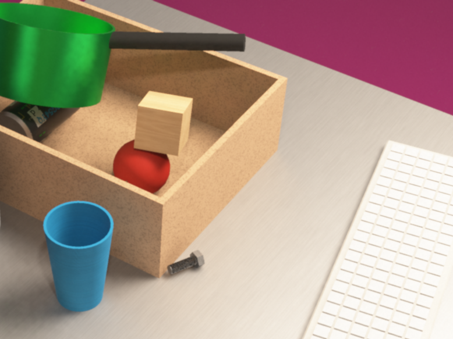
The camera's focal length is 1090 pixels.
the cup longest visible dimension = 0.4 feet
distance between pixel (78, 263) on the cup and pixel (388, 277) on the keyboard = 1.2 feet
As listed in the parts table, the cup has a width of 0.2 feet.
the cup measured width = 0.2 feet
